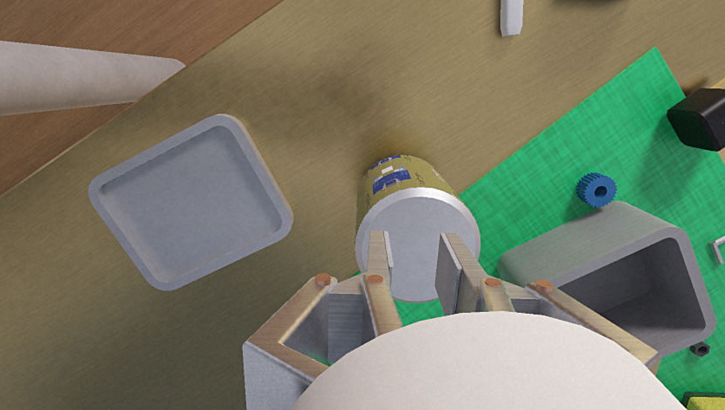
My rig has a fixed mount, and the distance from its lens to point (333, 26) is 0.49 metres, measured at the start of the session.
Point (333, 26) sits 0.49 metres from the camera.
